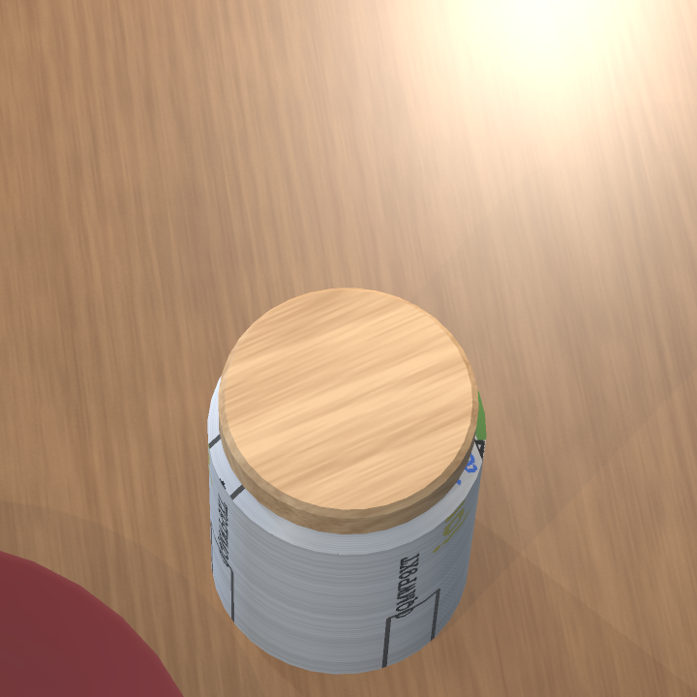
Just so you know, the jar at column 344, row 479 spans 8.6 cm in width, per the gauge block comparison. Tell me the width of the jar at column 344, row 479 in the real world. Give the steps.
Physical size = 8.6 cm (your figure)
Answer: 8.6 cm
